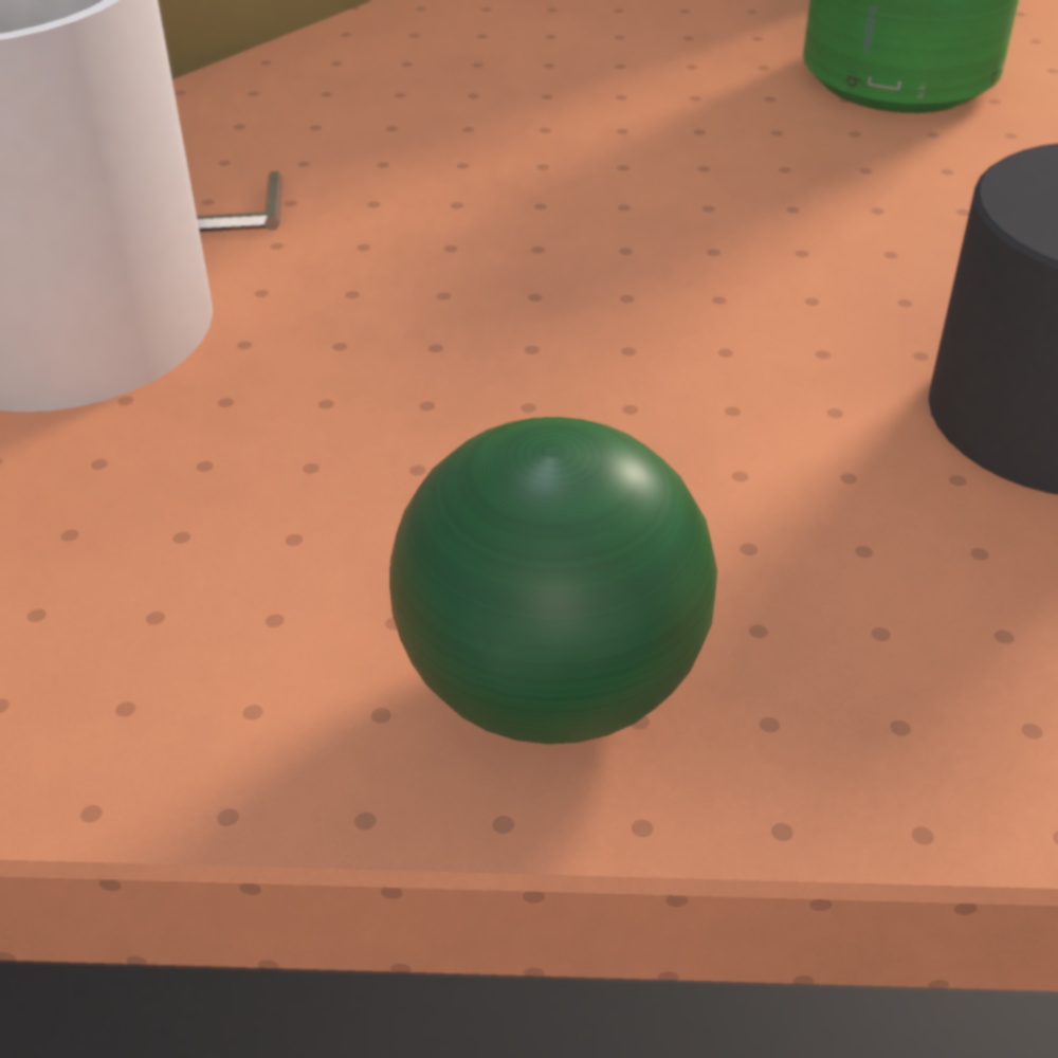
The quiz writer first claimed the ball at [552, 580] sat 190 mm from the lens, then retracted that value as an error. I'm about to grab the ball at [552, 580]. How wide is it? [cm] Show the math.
Depth ≈ 23.6 cm
Edge pixels: (389, 580), (716, 580)
Size in the image = 716 - 389 = 327 px
Focal length ≈ 1420 px
Physical size = depth × size in the image / focal length = 23.6 × 327 / 1420 = 5.4 cm
